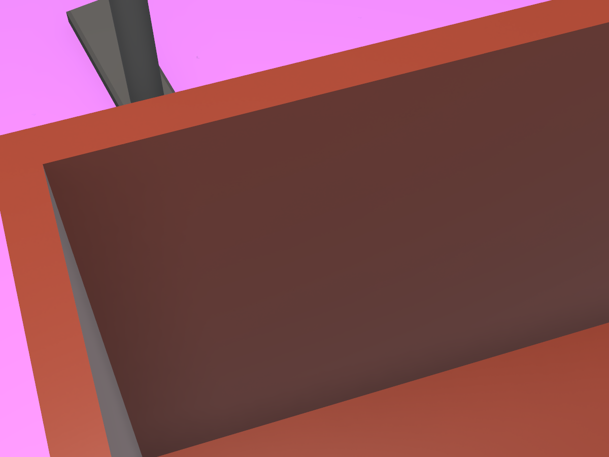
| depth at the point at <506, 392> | 508 millimetres |
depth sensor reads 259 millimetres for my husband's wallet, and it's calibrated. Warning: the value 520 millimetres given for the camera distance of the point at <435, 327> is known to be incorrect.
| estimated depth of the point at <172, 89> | 597 millimetres |
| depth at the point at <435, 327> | 473 millimetres |
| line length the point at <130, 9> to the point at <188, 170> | 217 millimetres |
